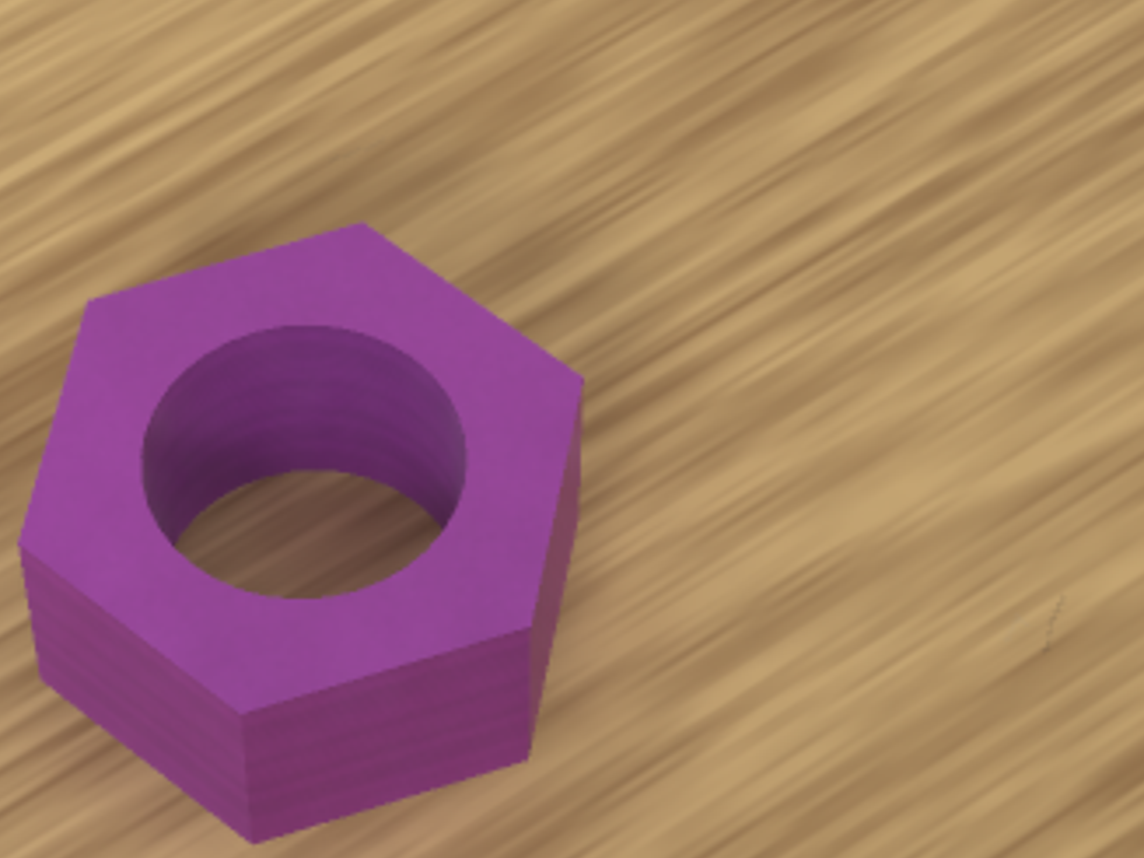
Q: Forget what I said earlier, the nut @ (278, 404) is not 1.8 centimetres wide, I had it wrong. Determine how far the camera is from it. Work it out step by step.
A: Real size ≈ 3.3 cm
Edges: (39, 476), (560, 585)
Apparent size = √((560 - 39)² + (585 - 476)²) = 532 px
Focal length ≈ 4490 px
Distance from the camera = focal length × real size / apparent size = 4490 × 3.3 / 532 = 27.9 cm
